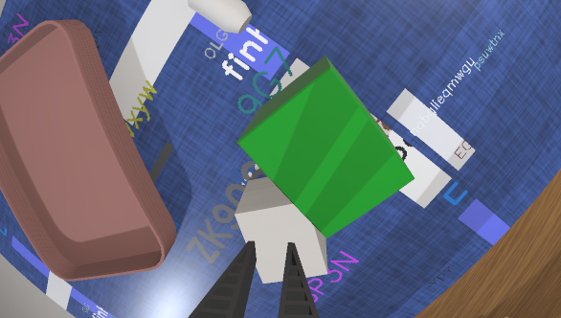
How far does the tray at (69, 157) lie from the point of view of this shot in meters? Roughly 0.216 metres
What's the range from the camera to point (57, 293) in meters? Roughly 0.288 metres
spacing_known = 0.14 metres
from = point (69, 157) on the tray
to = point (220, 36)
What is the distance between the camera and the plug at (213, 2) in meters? Roughly 0.146 metres
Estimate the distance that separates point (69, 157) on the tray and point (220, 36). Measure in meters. 0.14 metres
